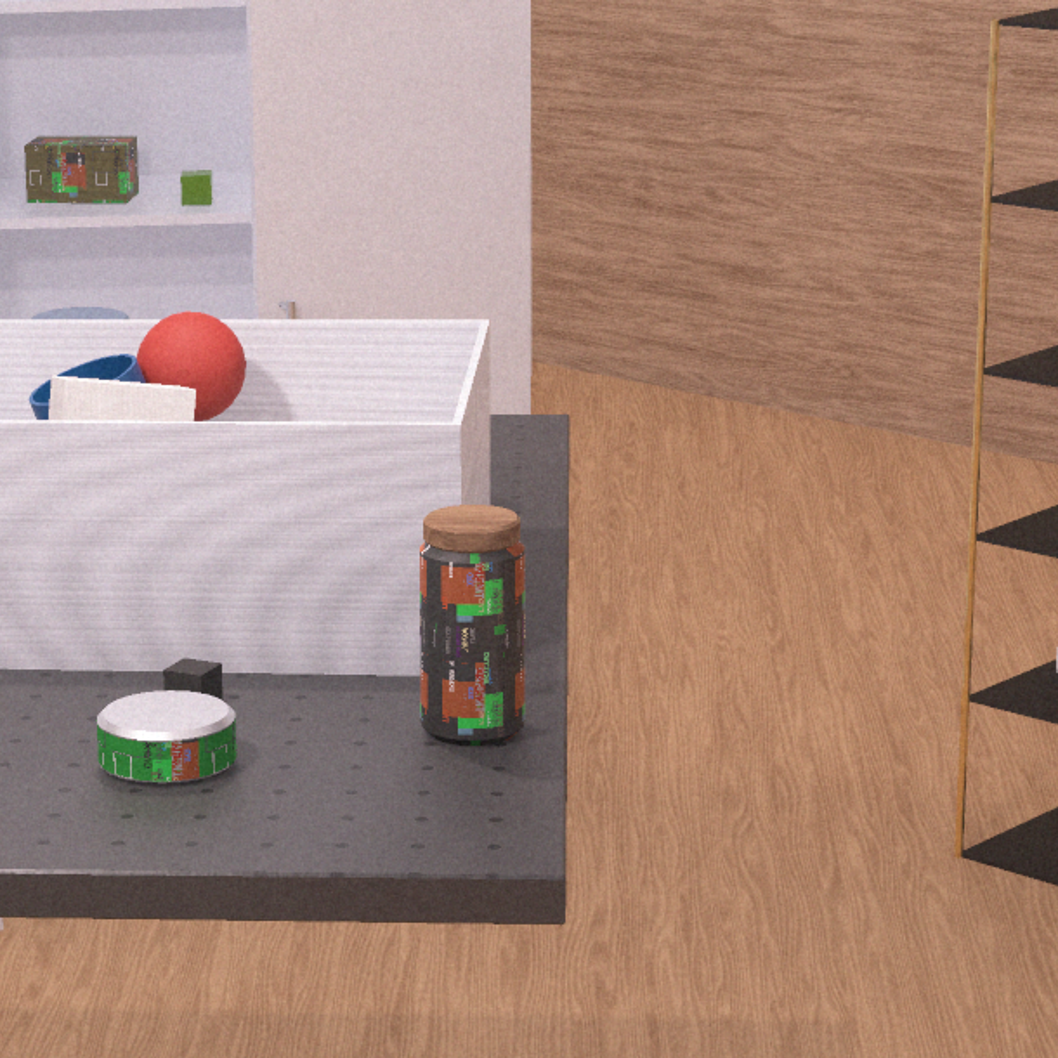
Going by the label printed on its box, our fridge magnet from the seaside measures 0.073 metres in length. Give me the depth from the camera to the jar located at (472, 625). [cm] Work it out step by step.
Physical size ≈ 14.7 cm
Edge pixels: (472, 505), (472, 744)
Size in pixels = 744 - 505 = 239 px
Focal length ≈ 3450 px
Distance = focal length × physical size / size in pixels = 3450 × 14.7 / 239 = 212.2 cm
